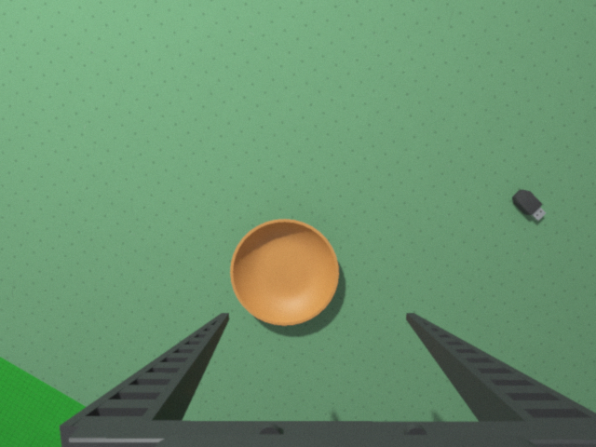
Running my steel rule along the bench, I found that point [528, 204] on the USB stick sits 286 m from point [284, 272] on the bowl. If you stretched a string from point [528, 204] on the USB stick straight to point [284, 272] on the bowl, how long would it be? That 286 m doesn't fit this picture. I'd estimate 286 mm.
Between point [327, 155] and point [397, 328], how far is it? 224 mm
